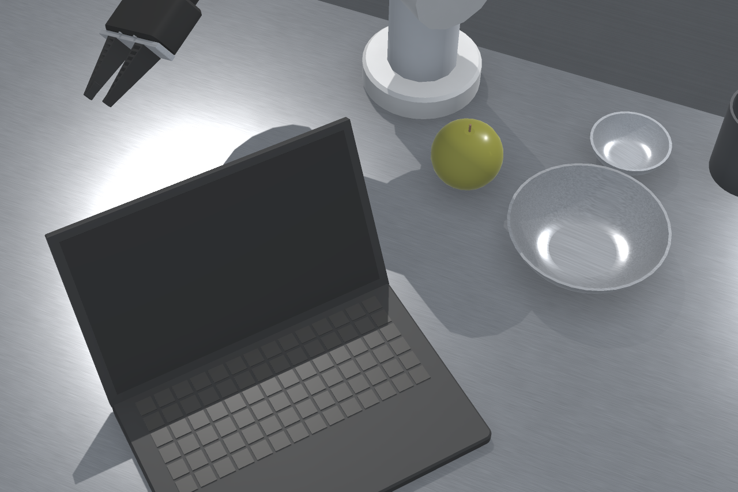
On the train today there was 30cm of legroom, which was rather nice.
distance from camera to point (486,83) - 145cm
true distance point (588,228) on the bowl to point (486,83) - 24cm
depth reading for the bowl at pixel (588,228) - 131cm
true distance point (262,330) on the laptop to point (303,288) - 6cm
